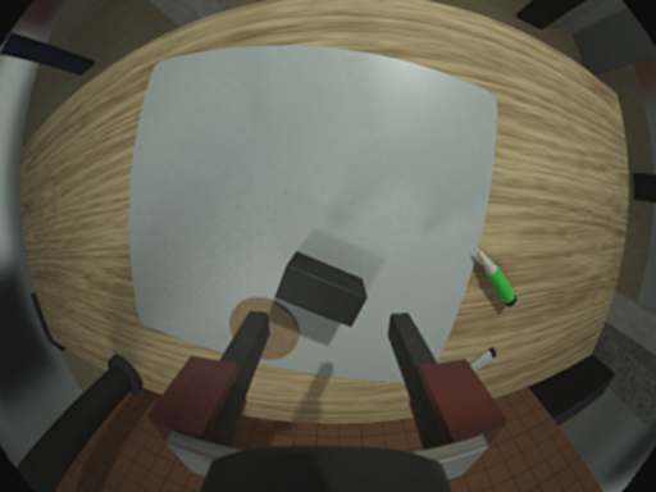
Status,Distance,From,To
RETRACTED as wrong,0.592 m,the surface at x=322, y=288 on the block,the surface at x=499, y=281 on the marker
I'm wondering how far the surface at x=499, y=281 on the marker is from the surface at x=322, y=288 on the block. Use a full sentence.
Going straight from the surface at x=322, y=288 on the block to the surface at x=499, y=281 on the marker covers 0.204 m.
